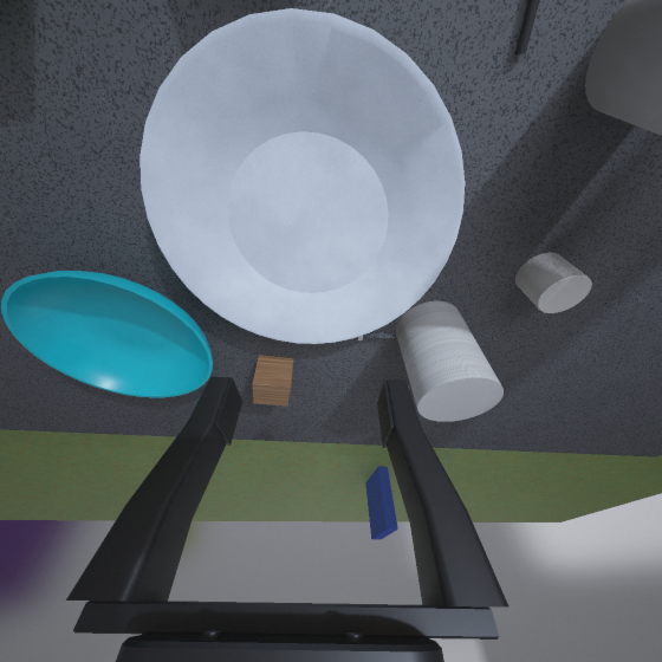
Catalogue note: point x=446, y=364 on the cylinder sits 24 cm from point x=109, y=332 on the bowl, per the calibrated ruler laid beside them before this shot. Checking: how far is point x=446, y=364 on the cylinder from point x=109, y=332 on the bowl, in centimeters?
It comes to 24 cm.

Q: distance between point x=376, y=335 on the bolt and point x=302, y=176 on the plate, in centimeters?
It comes to 12 cm.

